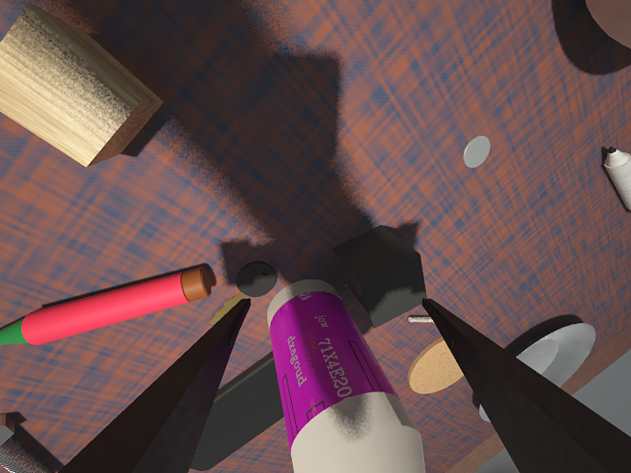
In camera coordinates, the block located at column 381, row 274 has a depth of 149 mm.
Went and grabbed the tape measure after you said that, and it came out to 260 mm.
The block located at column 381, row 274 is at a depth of 260 mm.
